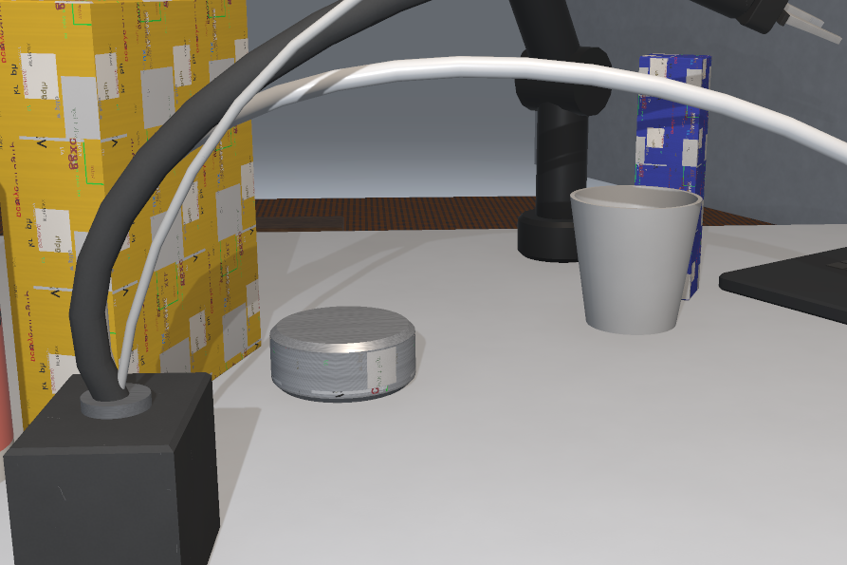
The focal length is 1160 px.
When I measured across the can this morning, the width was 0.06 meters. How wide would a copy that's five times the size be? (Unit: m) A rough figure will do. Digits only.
0.3

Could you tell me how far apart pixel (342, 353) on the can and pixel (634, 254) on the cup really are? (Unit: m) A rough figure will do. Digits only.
0.16

